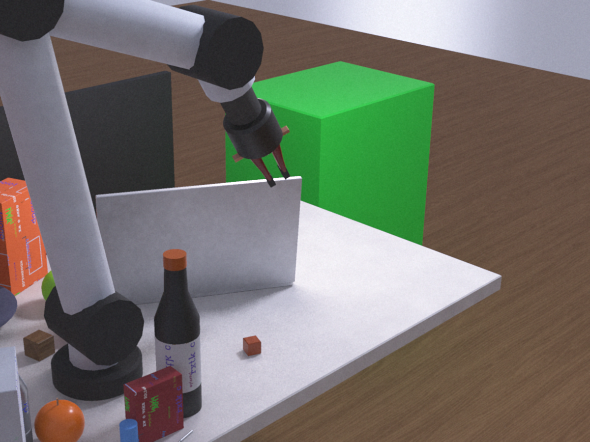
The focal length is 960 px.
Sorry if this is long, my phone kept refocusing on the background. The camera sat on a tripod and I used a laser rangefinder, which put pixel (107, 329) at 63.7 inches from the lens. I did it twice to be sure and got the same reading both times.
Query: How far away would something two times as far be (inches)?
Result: 127.4 inches
